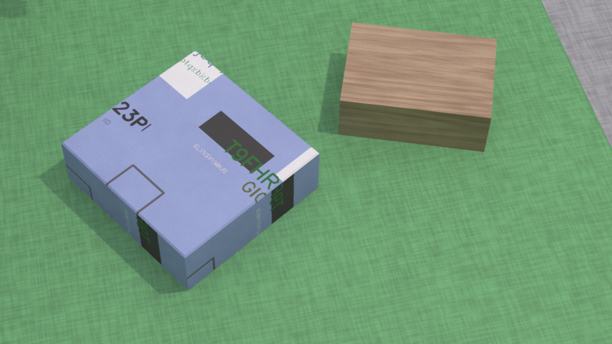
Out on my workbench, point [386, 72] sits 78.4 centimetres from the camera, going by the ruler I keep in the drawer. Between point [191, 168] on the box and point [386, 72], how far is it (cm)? 13.6 cm.
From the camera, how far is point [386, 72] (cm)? 78.4 cm.
